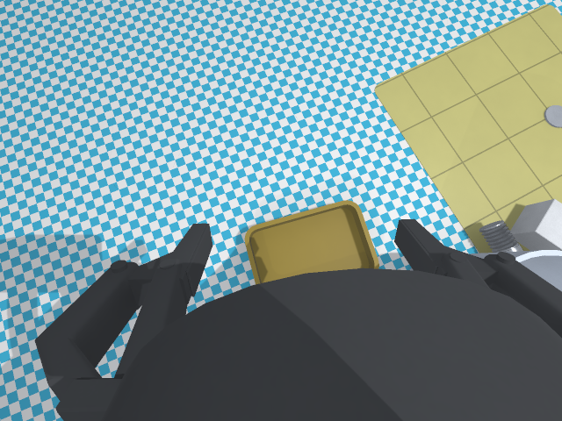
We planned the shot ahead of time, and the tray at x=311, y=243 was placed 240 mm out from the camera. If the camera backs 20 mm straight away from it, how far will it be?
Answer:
260 mm
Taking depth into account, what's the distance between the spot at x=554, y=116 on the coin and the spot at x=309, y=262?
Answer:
281 mm
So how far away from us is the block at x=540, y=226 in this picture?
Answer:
217 mm
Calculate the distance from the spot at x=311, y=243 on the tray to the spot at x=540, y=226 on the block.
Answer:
184 mm
